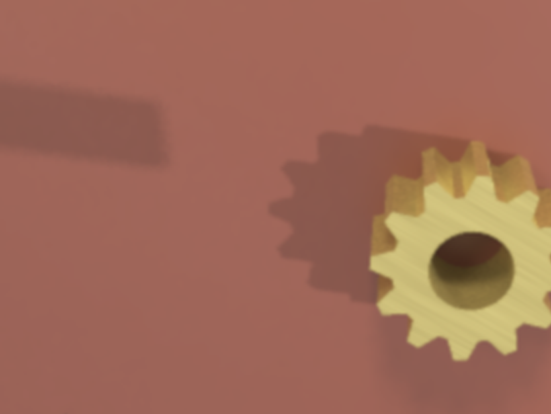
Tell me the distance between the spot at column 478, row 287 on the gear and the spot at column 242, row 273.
47 mm
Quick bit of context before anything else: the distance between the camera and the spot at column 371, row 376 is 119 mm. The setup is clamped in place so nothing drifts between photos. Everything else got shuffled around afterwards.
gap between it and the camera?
119 mm
